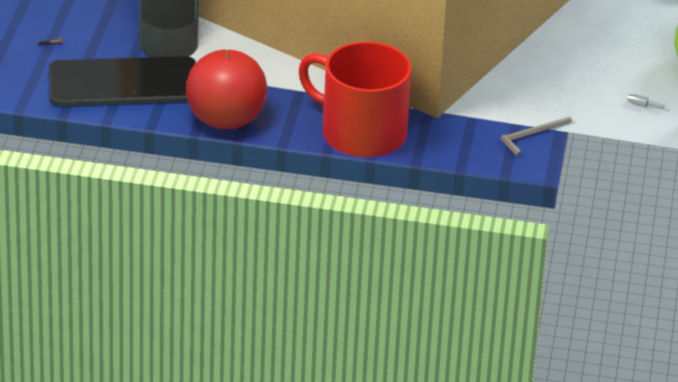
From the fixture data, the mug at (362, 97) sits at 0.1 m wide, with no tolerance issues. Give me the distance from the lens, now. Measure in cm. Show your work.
Actual size = 10.0 cm (your figure)
Edges: (323, 110), (409, 87)
Size in the image = √((409 − 323)² + (110 − 87)²) = 89 px
Focal length ≈ 2880 px
Distance = focal length × actual size / size in the image = 2880 × 10.0 / 89 = 323.6 cm
